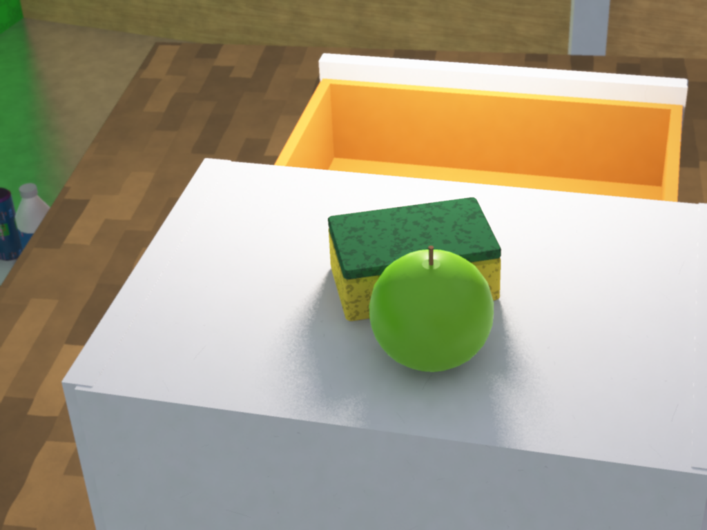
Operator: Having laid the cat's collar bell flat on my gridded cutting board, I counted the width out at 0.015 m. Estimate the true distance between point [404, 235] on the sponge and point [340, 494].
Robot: 0.144 m
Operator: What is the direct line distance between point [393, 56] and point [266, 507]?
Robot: 1.578 m
